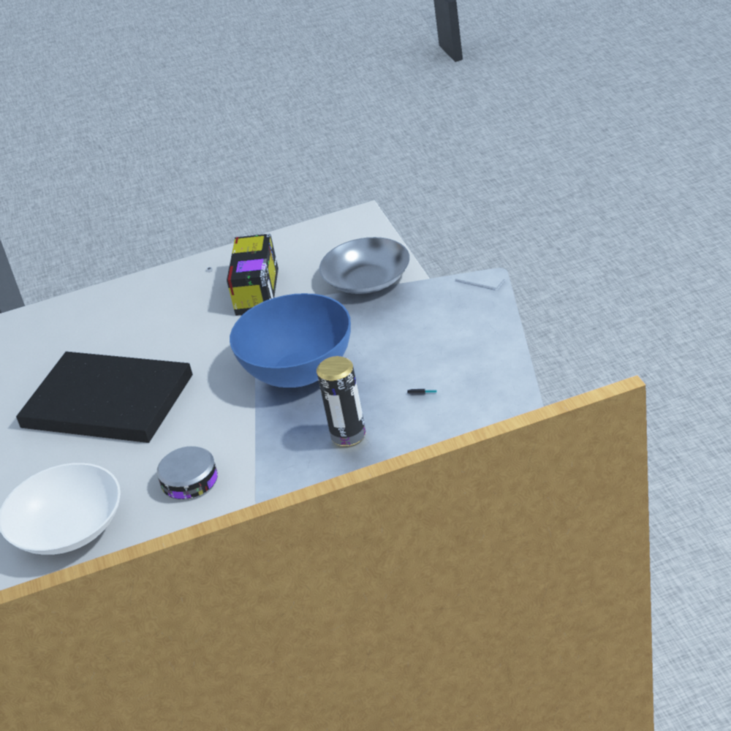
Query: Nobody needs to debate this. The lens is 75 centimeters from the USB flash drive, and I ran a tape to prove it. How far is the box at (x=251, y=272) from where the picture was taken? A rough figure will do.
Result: about 227 centimeters
